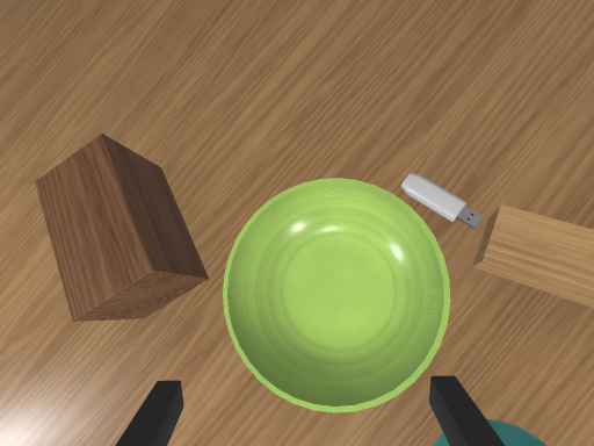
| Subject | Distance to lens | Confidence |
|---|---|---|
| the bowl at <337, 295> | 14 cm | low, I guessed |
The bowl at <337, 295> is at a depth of 23 cm.
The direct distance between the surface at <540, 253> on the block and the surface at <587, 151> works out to 8 cm.
